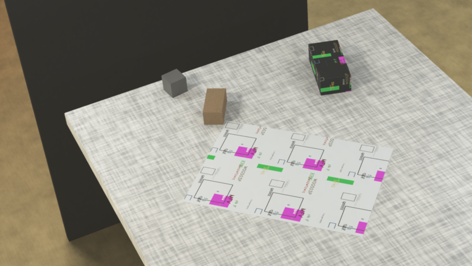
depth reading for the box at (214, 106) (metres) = 1.8
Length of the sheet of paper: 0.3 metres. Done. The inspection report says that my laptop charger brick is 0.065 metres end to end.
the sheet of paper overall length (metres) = 0.3
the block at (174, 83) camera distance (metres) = 1.9
